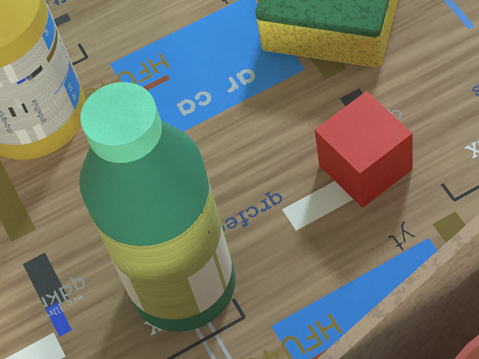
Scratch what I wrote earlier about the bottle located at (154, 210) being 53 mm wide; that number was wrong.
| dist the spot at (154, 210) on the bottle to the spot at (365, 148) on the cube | 138 mm |
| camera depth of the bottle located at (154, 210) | 487 mm |
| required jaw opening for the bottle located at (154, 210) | 51 mm |
